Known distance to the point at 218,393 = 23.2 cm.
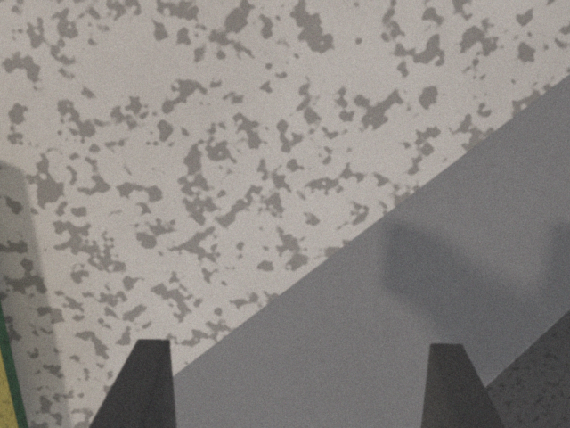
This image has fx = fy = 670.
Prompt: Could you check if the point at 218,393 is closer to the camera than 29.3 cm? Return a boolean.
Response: True

